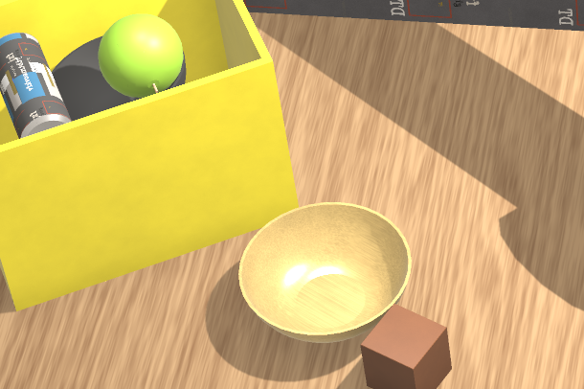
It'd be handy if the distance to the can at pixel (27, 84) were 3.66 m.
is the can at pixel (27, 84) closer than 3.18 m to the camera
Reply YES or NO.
YES.
